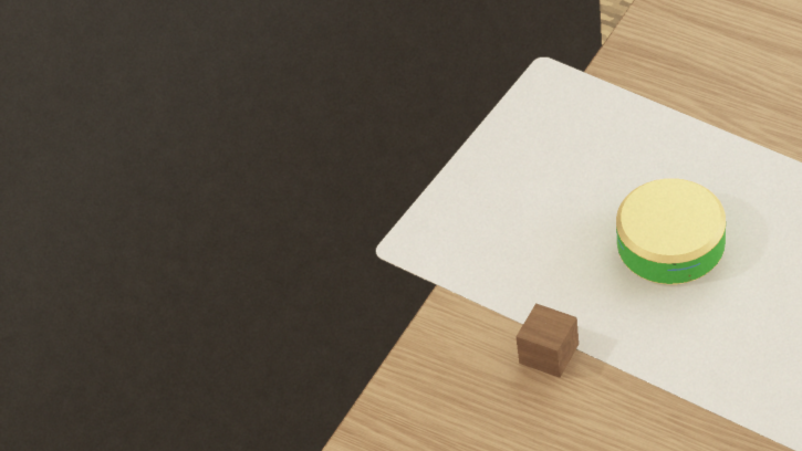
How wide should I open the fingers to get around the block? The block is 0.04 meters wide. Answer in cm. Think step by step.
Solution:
Actual size ≈ 4.0 cm, as given
There's nothing to calculate: the width is 4.0 cm.
